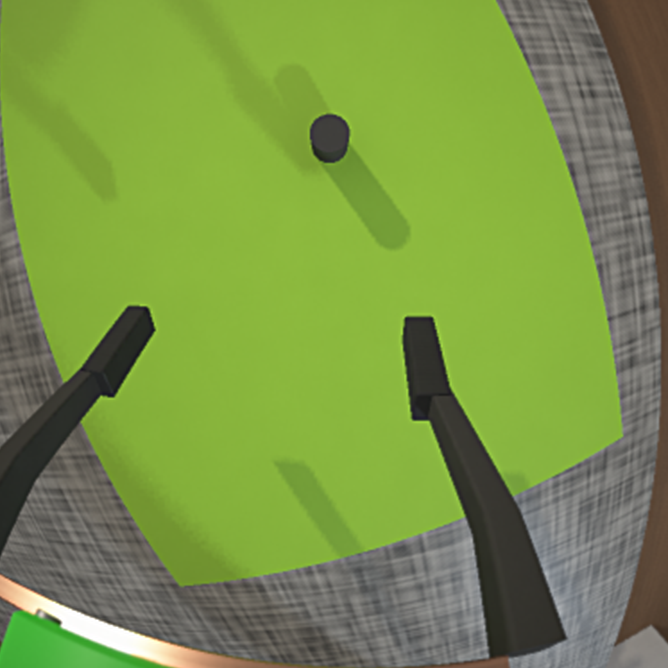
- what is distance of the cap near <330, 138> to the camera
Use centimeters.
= 15.8
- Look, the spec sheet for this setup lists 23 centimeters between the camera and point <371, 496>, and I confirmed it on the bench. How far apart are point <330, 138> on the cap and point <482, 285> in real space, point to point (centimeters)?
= 11
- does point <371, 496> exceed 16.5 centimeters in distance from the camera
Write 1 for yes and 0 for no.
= 1
